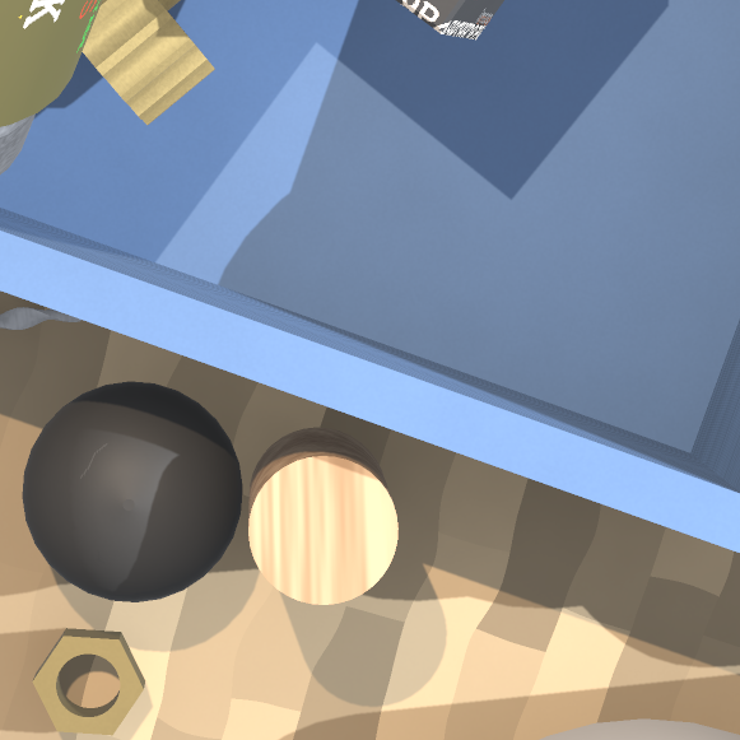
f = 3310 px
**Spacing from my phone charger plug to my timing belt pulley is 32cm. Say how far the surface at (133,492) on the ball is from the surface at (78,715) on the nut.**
6cm

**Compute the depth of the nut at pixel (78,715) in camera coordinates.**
65.8cm

